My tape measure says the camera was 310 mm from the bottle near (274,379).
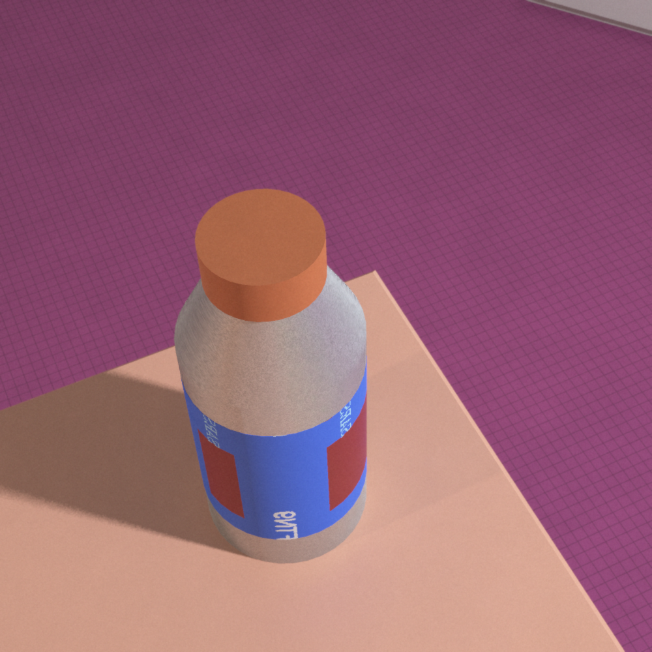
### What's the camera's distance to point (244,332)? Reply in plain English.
Depth: 305 mm.

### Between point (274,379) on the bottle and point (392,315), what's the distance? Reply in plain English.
It comes to 143 mm.

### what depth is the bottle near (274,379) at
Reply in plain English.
310 mm, as you mentioned.

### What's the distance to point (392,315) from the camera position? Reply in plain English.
447 mm from the camera.

